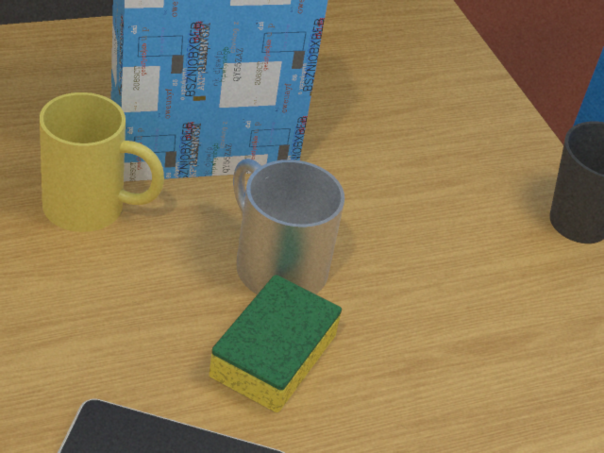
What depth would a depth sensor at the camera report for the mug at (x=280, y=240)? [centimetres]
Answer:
87
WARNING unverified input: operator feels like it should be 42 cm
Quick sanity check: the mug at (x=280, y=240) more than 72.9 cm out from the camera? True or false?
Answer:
true
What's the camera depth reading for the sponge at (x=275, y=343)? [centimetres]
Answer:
84.2
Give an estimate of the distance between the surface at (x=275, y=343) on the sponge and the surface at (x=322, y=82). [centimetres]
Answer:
38.2
